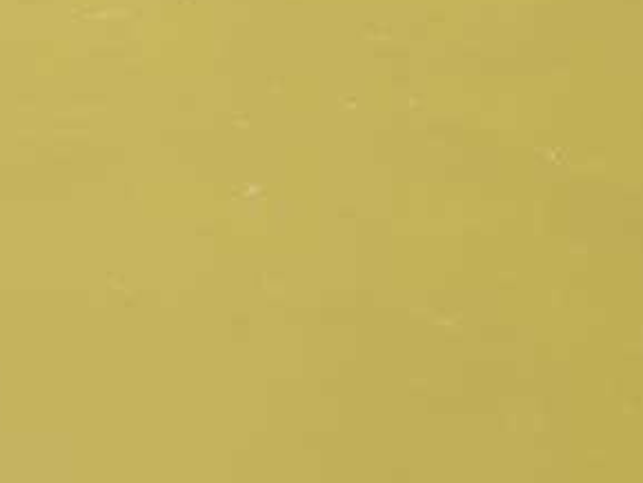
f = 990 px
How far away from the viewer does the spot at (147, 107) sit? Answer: 9.9 inches.
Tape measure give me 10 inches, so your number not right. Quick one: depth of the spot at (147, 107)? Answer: 10 inches.
